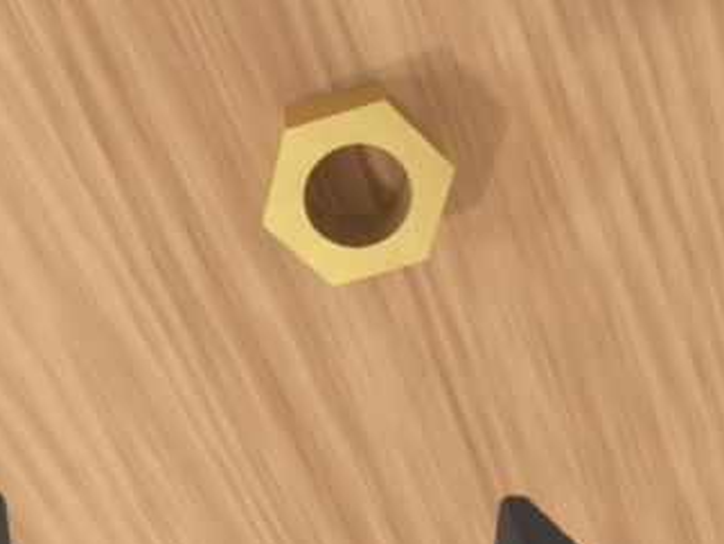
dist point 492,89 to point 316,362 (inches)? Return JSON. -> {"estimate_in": 3.2}
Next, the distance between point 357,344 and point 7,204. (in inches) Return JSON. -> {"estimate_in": 3.7}
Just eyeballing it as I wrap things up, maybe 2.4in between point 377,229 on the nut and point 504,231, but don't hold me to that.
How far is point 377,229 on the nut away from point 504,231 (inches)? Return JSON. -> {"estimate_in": 1.4}
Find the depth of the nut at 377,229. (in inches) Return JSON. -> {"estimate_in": 10.1}
